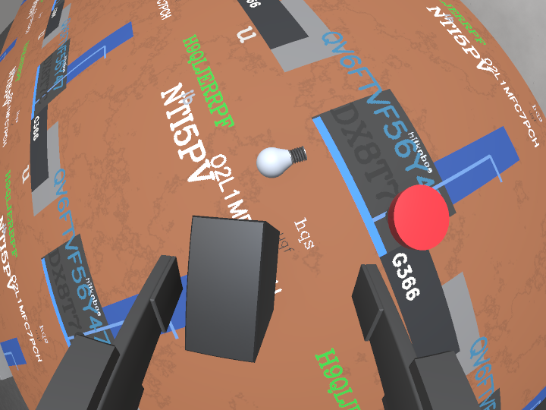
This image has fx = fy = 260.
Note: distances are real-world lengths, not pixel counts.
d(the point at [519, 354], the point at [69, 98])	61 cm
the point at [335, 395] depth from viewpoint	17.3 cm
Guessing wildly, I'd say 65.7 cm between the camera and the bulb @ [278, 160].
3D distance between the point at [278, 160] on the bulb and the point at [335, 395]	19.7 cm
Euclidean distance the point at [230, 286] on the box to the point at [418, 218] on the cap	14.9 cm
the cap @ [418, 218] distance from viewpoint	17.6 cm
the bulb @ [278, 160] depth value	18.4 cm
